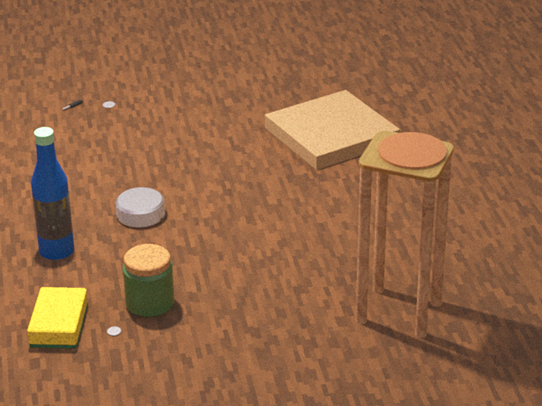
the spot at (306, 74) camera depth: 2.93 meters
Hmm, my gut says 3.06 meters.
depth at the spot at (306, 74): 2.93 meters
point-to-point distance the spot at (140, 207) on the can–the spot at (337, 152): 0.4 meters
